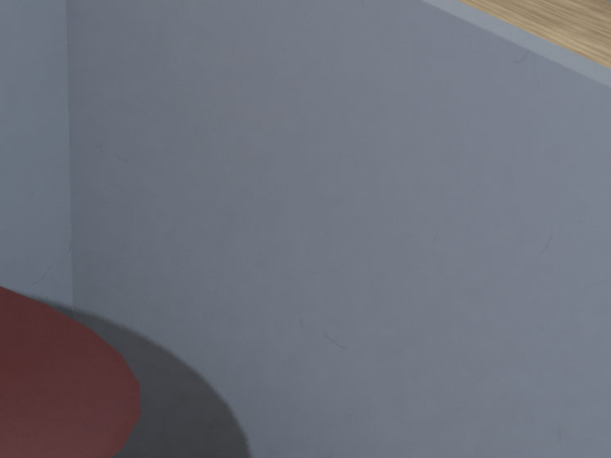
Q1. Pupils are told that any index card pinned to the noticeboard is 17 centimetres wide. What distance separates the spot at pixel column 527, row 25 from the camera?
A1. around 116.4 centimetres

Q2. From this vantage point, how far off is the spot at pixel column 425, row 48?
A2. around 29 centimetres

